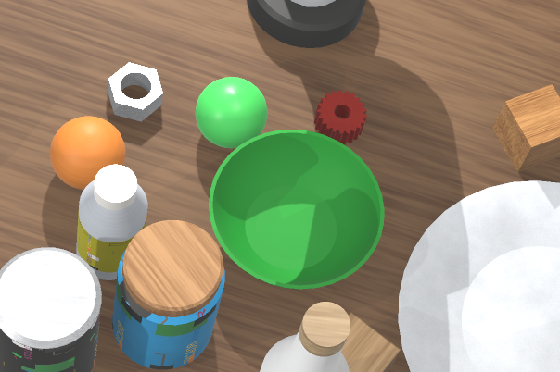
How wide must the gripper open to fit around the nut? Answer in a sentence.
Edge to edge, the nut spans 4.3 centimetres.
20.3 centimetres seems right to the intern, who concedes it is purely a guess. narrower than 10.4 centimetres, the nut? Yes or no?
yes
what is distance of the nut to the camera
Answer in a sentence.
The camera sees the nut at a depth of 134.9 centimetres.
